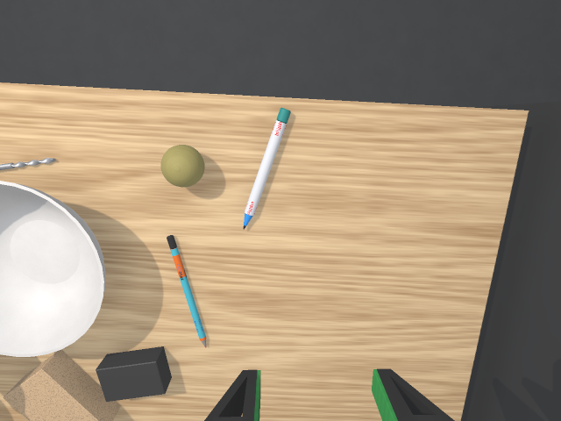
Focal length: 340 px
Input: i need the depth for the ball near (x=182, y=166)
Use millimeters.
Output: ~305 mm
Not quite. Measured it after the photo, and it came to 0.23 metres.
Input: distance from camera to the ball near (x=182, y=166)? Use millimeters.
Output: 230 mm
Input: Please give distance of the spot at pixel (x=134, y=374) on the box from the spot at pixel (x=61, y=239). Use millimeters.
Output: ~122 mm
